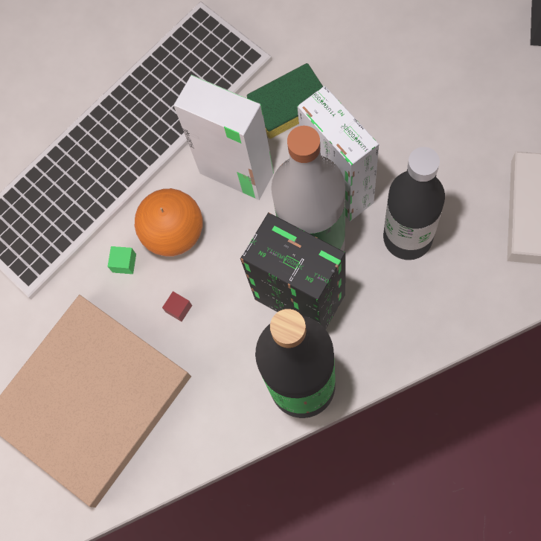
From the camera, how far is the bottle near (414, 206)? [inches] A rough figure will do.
37
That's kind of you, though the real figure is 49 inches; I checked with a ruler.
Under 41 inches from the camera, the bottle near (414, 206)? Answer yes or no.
No
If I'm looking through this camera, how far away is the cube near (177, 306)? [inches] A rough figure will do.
56
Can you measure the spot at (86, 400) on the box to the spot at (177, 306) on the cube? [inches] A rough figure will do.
8
